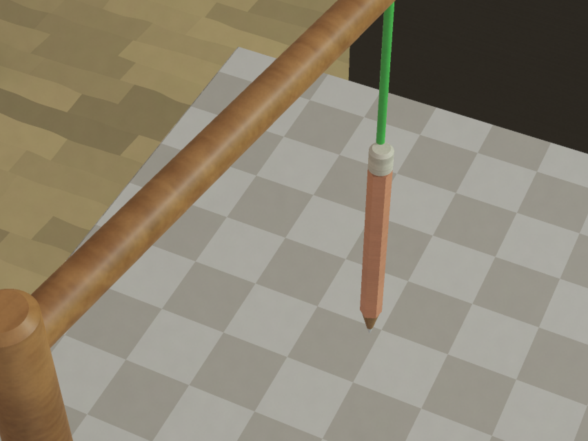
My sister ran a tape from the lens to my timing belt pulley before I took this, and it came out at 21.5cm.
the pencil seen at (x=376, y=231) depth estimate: 39.5cm
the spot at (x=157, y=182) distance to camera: 27.2cm
